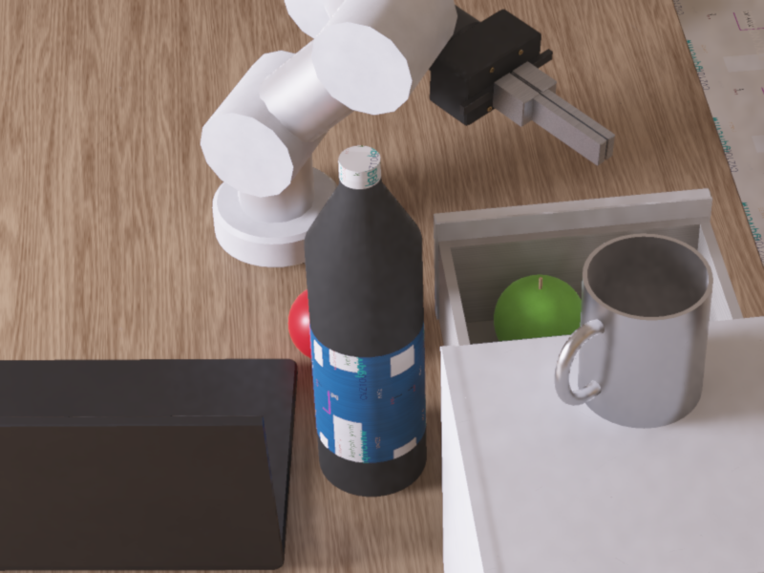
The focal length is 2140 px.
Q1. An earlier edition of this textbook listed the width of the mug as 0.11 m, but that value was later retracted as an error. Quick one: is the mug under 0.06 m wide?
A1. no

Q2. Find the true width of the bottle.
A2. Around 0.09 m across.

